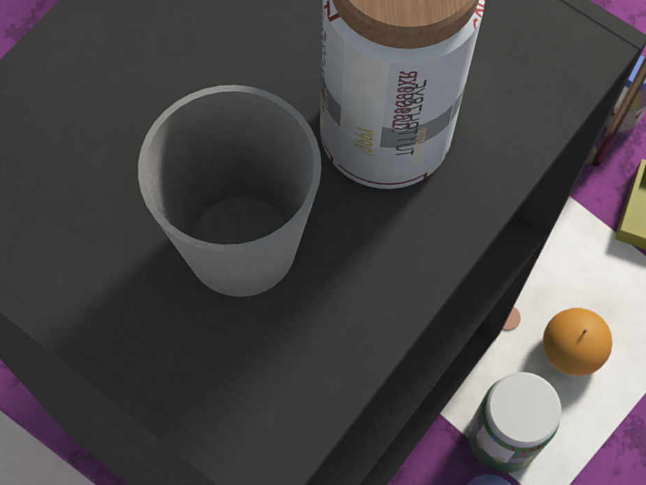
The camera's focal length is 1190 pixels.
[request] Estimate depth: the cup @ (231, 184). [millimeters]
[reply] 575 millimeters.
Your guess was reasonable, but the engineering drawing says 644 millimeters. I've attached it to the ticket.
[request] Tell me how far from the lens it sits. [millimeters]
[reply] 644 millimeters.
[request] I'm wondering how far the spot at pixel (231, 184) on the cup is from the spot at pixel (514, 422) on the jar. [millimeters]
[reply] 532 millimeters.
